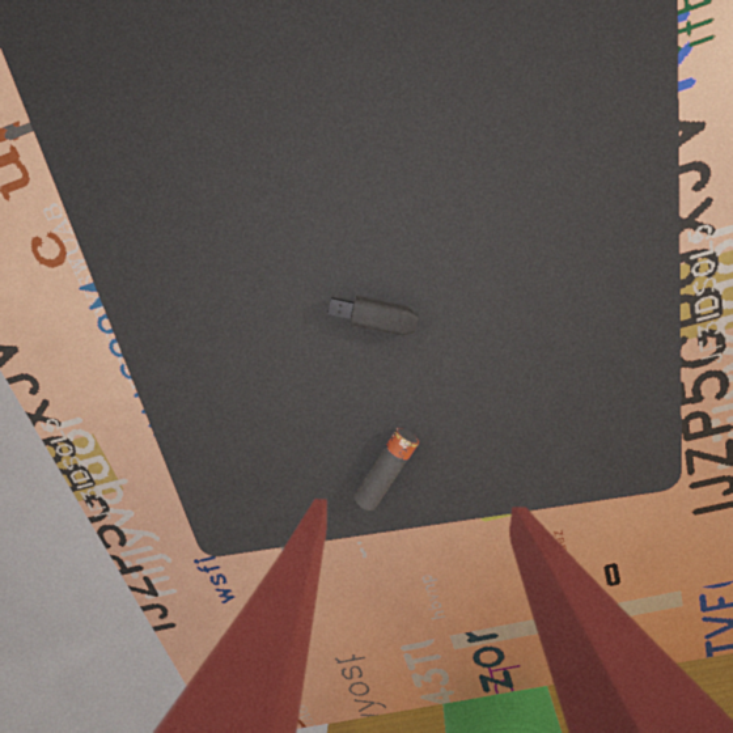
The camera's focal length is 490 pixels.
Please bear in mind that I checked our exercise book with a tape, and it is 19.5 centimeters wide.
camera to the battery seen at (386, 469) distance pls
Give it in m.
0.27 m
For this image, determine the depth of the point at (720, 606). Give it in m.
0.308 m
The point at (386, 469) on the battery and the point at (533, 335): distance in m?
0.106 m
